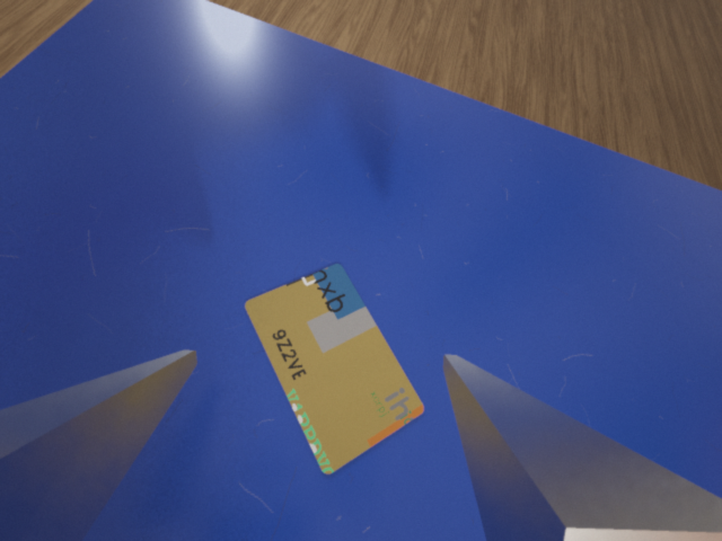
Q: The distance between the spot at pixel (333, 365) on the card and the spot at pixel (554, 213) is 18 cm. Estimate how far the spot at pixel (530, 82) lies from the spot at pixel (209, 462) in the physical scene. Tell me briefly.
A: It comes to 216 cm.
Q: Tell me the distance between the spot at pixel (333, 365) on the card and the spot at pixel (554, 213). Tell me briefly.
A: Straight line: 18 cm.
